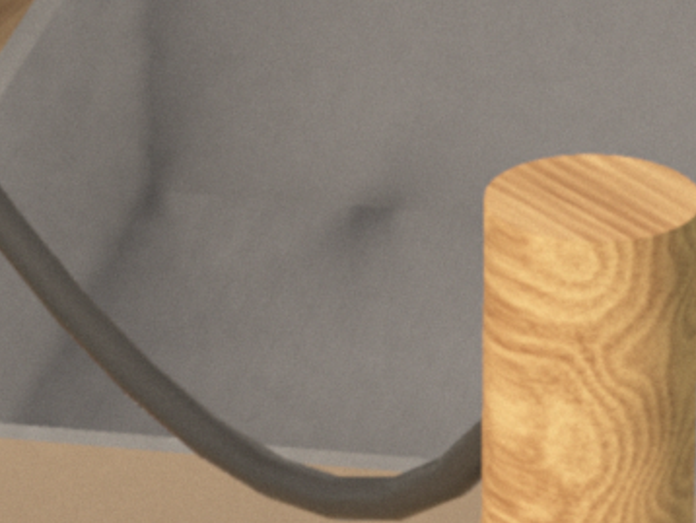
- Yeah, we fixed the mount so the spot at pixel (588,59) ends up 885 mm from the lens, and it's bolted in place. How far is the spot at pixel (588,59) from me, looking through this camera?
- 885 mm
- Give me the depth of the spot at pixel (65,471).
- roughly 708 mm
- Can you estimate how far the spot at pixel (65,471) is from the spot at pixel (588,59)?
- roughly 198 mm
